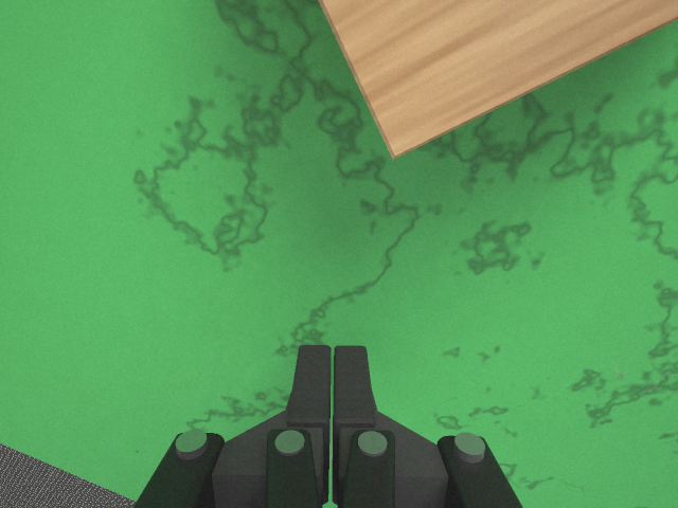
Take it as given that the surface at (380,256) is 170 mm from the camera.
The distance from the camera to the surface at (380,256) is 170 mm.
